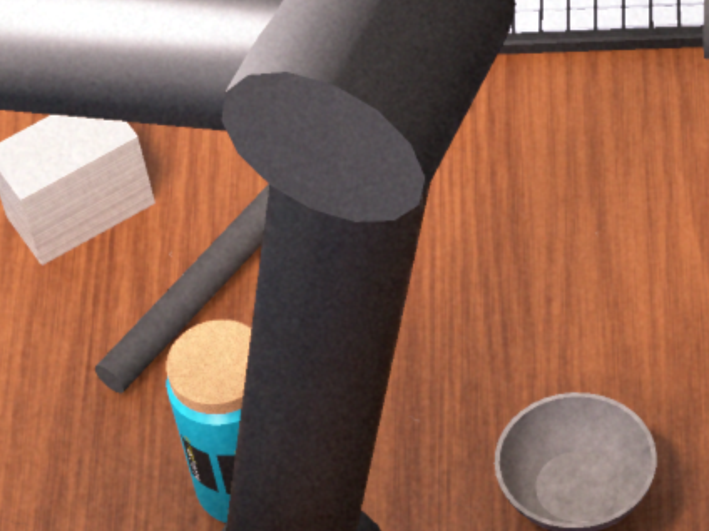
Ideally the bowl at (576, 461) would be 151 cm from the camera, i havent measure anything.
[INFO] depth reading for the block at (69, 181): 191 cm
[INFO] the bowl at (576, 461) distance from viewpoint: 181 cm
